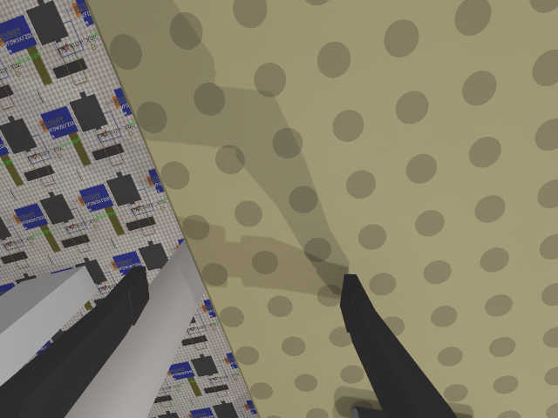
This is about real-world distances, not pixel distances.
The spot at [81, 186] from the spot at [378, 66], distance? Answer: 118.7 centimeters.
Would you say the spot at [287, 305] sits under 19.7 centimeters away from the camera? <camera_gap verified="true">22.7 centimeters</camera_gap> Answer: No.
